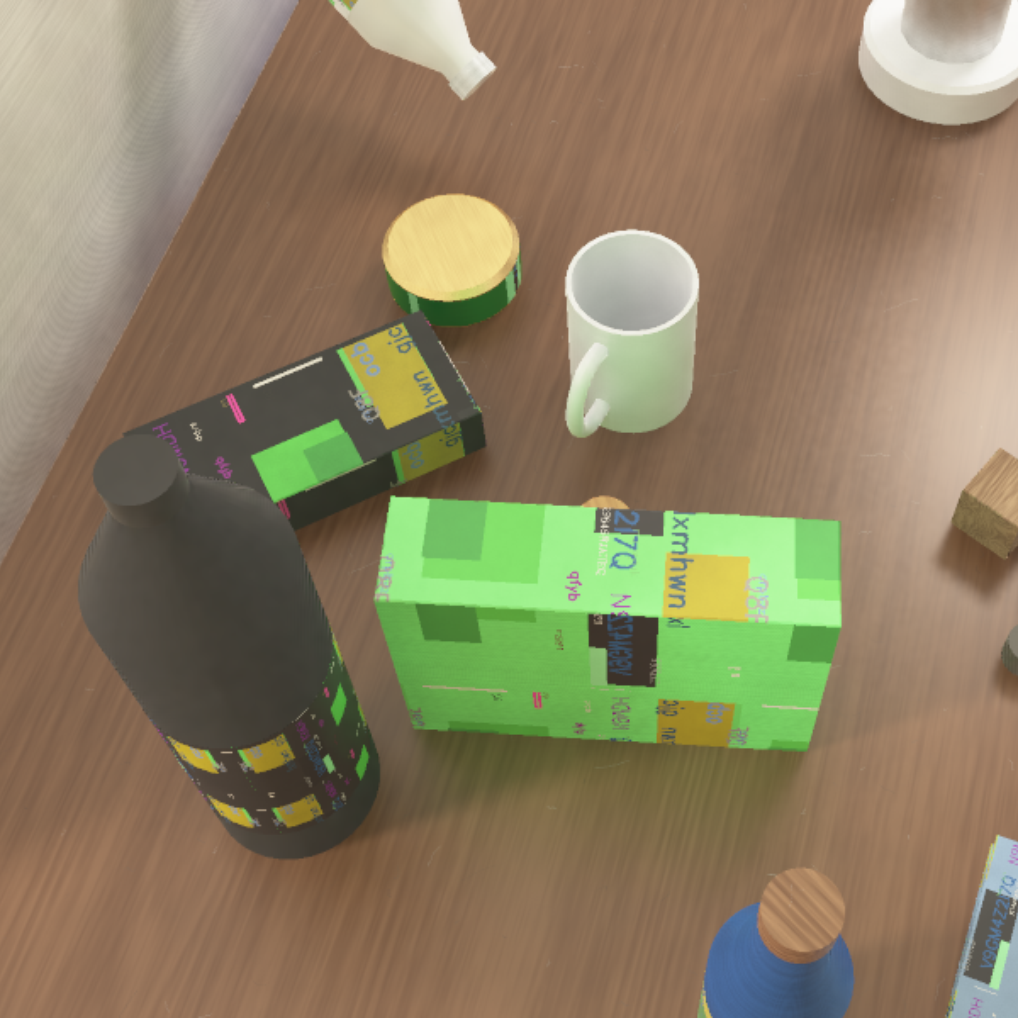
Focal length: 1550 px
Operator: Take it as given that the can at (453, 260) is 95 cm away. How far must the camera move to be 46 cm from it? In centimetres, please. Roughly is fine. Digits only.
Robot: 49
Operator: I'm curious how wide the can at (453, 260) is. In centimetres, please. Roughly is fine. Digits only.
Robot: 8
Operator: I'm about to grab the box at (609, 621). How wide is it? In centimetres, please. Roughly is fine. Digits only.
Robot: 21
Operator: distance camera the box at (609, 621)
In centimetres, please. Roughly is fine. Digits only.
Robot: 70
